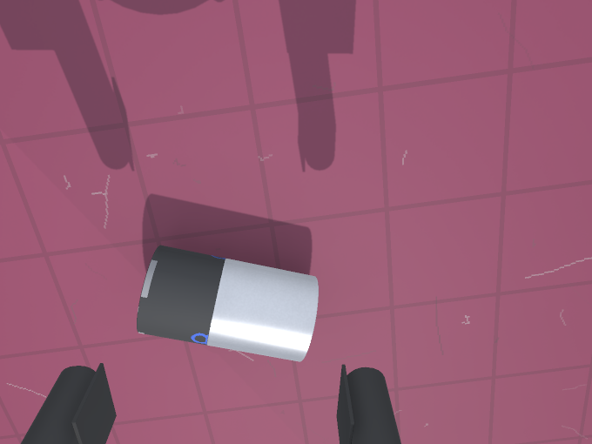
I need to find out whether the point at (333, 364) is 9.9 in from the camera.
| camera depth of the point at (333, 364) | 7.9 in. |
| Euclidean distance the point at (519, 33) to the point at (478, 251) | 3.2 in. |
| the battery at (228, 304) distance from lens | 6 in. |
